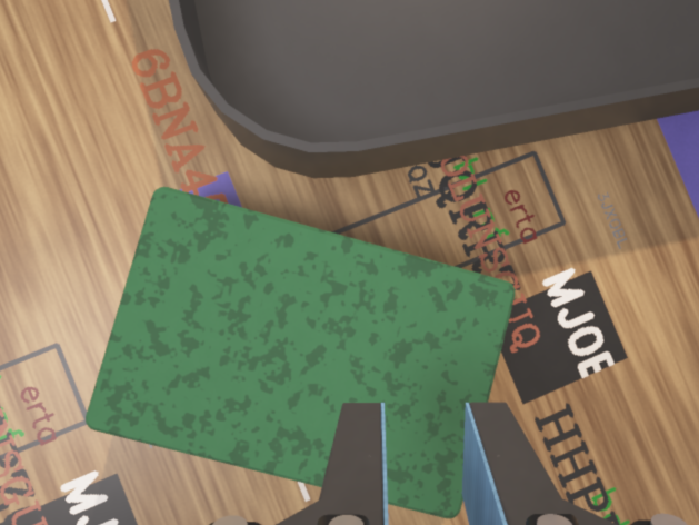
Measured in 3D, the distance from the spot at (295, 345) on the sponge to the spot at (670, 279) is 12.2 cm.
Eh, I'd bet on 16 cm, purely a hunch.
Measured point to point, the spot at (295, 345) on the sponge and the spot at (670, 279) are 12.2 cm apart.
